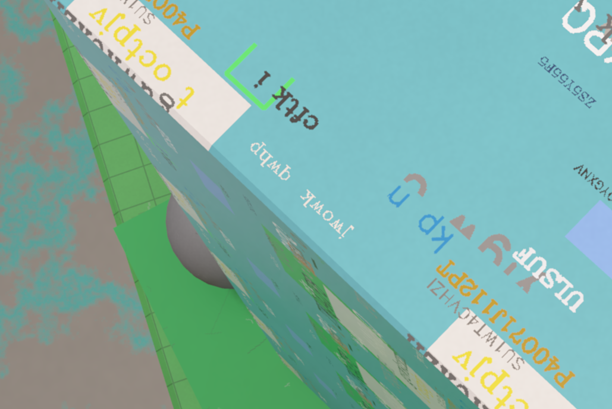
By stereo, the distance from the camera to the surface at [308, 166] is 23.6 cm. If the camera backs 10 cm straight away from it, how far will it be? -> 33.6 cm
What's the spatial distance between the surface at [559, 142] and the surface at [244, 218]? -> 5.8 cm
